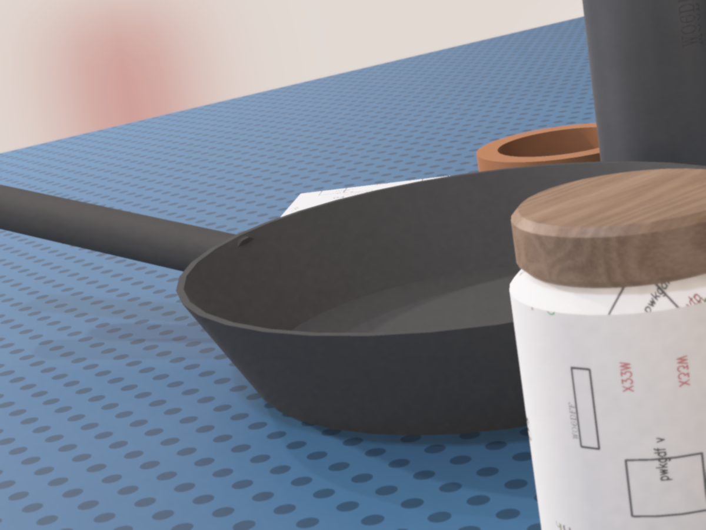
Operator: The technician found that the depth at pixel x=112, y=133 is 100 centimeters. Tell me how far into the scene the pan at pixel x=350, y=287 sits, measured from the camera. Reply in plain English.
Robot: The depth is 48 centimeters.
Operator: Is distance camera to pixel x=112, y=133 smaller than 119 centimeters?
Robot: yes
